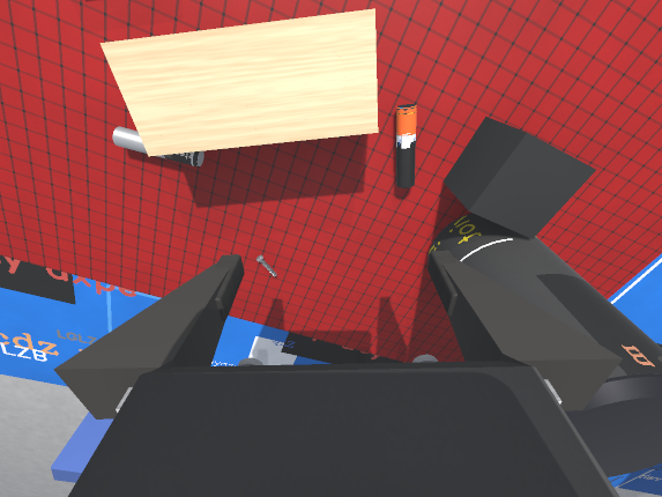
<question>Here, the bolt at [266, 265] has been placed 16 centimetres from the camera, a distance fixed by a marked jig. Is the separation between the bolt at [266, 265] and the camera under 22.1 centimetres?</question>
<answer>Yes.</answer>
